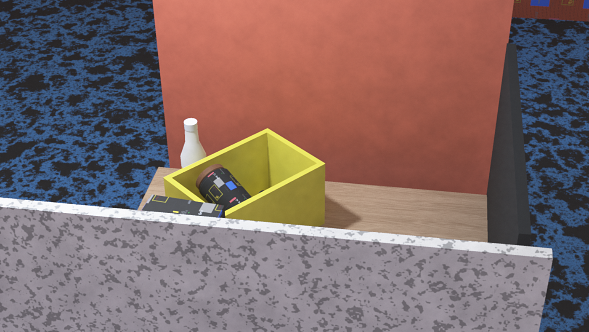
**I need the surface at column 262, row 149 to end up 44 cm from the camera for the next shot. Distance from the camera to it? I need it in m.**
About 2.2 m.

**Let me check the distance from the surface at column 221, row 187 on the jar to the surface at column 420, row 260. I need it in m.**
About 0.85 m.

